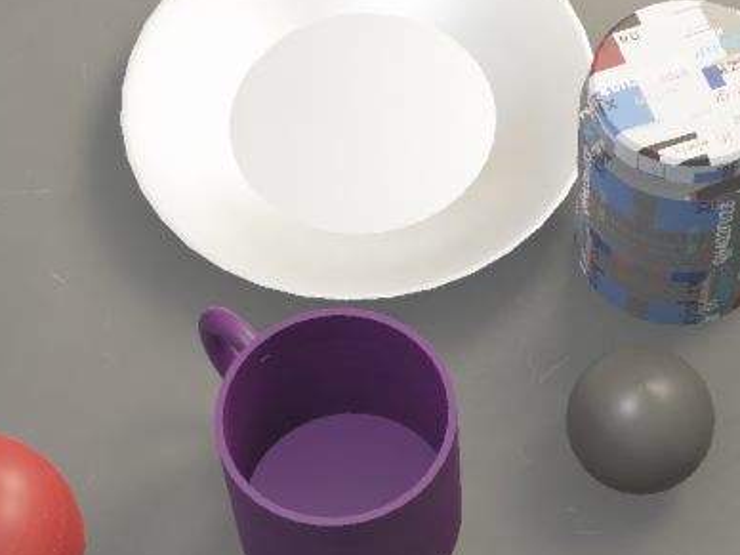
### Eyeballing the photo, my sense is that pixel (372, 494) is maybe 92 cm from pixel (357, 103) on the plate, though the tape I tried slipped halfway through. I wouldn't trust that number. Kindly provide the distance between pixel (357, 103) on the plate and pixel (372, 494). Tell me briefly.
From pixel (357, 103) on the plate to pixel (372, 494) it is 18.3 cm.

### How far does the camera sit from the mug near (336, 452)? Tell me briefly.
The distance from the camera to the mug near (336, 452) is 92.4 cm.

